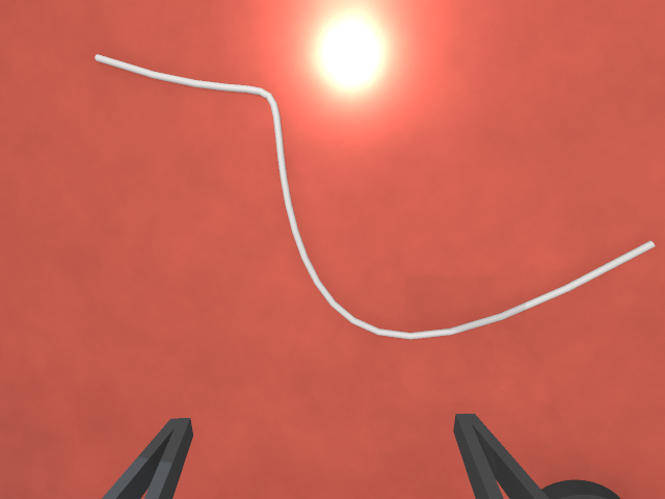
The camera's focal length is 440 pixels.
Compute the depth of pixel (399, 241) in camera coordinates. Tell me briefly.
About 14 inches.
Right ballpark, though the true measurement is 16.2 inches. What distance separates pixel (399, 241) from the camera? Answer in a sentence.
It's 16.2 inches.
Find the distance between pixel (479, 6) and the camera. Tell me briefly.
14.2 inches.
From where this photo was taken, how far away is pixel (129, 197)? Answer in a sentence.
The depth is 17.2 inches.
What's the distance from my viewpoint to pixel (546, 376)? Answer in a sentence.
It's 16.5 inches away.
